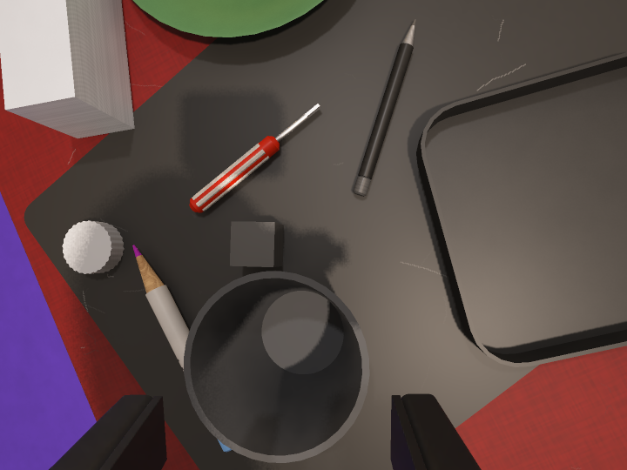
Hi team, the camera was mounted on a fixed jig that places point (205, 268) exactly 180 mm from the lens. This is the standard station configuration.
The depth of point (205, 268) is 180 mm.
